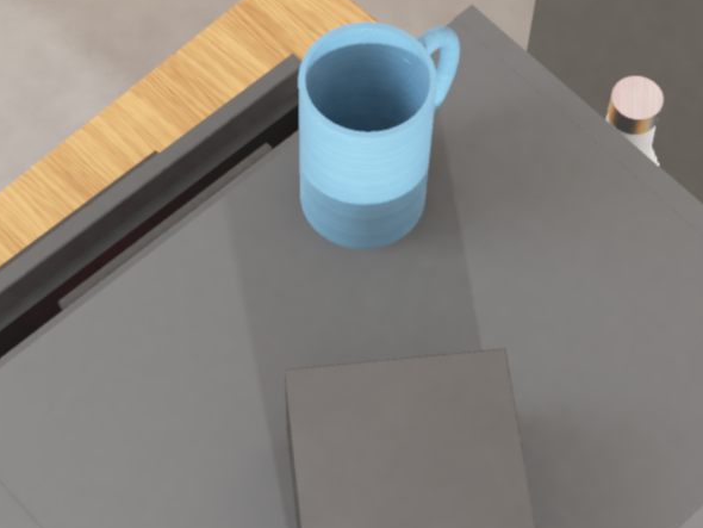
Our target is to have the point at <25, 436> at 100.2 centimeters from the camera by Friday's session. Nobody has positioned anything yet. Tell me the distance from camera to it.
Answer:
92.4 centimeters
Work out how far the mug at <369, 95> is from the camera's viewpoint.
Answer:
96.3 centimeters
